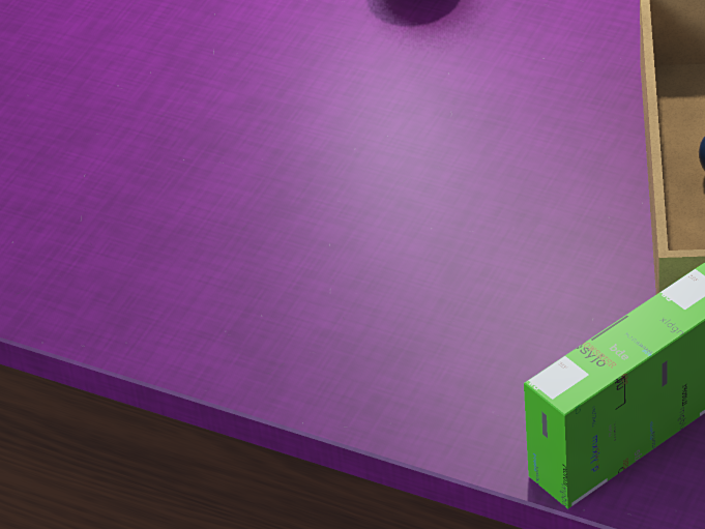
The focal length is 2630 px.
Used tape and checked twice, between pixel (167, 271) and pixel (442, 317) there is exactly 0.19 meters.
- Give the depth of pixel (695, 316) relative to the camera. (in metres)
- 1.56 meters
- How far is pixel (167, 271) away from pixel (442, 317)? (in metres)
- 0.19 meters
